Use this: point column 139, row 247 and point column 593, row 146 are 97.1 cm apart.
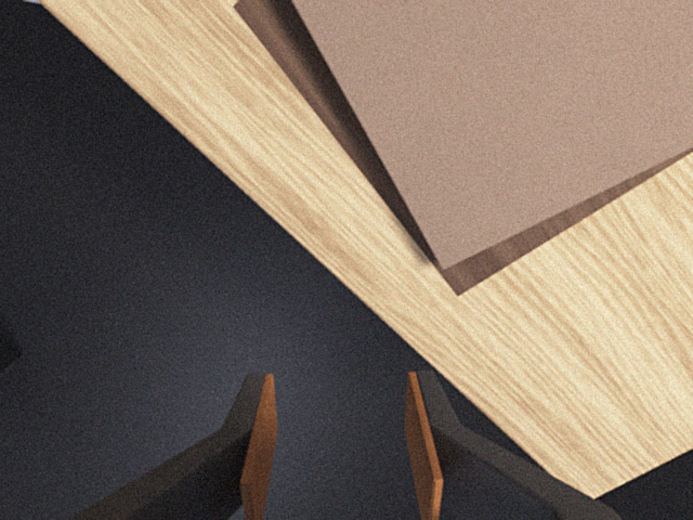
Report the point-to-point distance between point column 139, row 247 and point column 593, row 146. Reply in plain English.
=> Straight line: 97.1 cm.
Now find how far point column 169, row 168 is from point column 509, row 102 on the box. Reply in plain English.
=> Straight line: 82.3 cm.
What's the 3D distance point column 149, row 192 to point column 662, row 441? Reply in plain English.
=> Straight line: 95.6 cm.
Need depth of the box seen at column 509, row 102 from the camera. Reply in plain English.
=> Depth: 26.4 cm.
